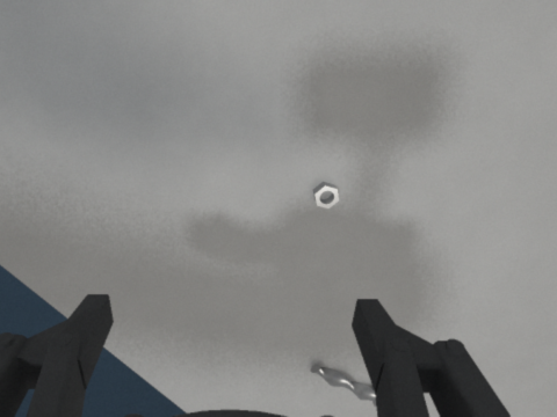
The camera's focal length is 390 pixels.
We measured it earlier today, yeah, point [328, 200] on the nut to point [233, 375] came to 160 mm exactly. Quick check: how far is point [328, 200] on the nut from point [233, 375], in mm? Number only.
160
